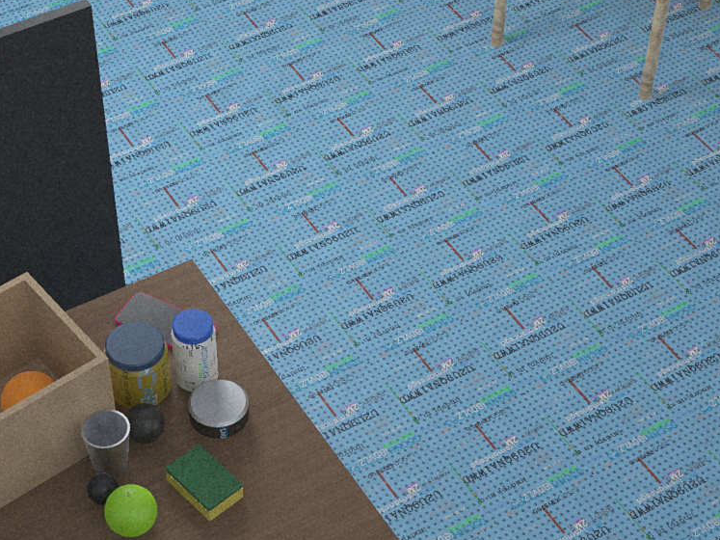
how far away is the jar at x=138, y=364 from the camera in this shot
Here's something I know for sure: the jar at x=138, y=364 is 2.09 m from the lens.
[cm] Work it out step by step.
Depth ~ 209.0 cm (your figure)
So the depth is 209.0 cm.
